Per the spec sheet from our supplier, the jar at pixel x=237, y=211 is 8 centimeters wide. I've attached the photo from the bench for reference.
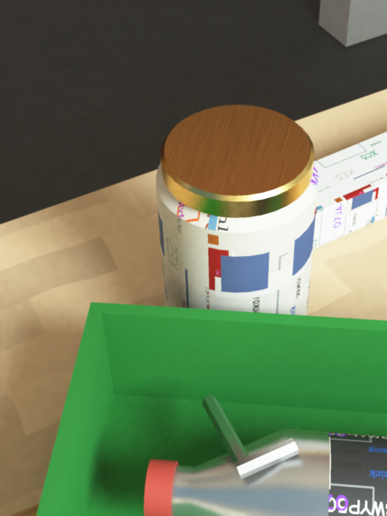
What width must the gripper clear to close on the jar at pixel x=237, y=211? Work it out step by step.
Real size ≈ 8.0 cm (your figure)
Answer: 8.0 cm
